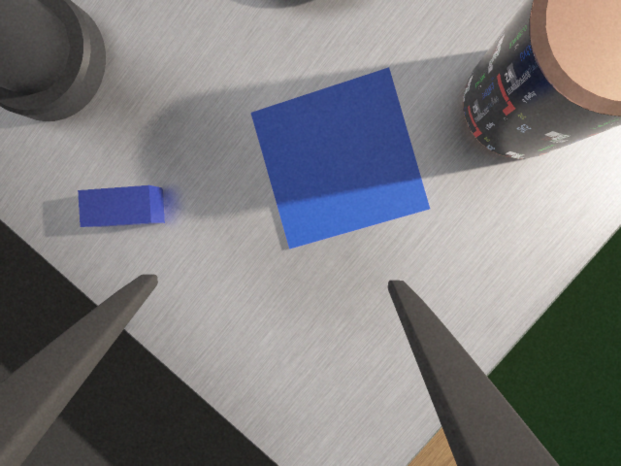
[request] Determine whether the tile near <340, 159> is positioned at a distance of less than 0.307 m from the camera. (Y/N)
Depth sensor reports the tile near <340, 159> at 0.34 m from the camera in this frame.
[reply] N
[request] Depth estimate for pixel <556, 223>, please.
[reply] 0.326 m
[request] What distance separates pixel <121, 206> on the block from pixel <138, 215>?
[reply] 0.016 m
